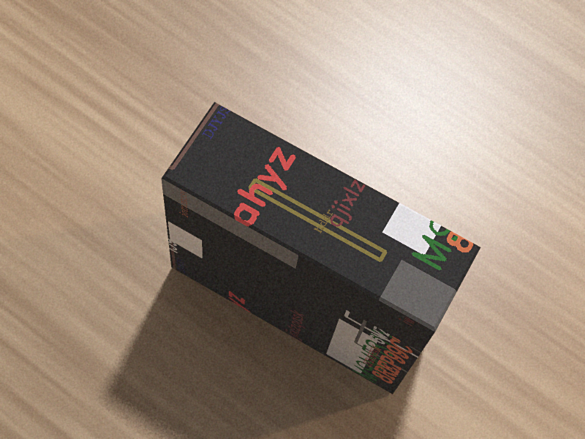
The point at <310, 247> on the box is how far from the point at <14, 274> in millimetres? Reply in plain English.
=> It's about 116 mm.
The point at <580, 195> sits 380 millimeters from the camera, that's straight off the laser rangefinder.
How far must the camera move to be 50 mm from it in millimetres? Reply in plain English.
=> That comes to 330 mm.
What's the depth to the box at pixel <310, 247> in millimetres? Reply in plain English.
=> 286 mm from the camera.
